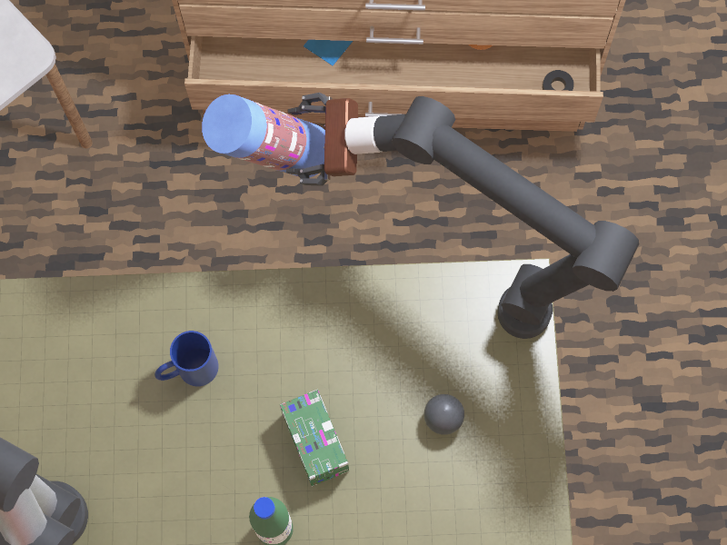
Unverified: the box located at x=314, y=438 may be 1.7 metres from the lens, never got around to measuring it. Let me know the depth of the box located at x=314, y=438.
Depth: 2.33 metres.
